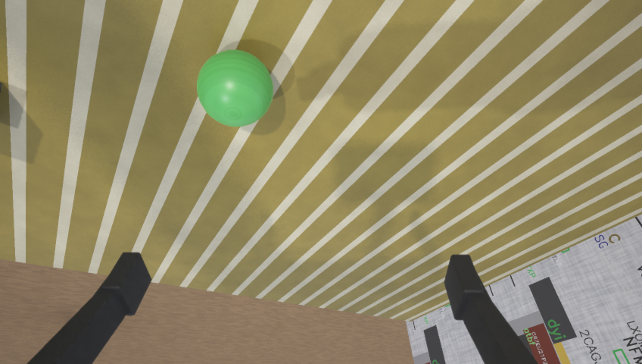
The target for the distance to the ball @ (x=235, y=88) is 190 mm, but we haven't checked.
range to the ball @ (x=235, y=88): 195 mm
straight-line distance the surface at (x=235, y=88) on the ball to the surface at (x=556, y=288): 458 mm
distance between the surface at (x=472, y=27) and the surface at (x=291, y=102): 120 mm
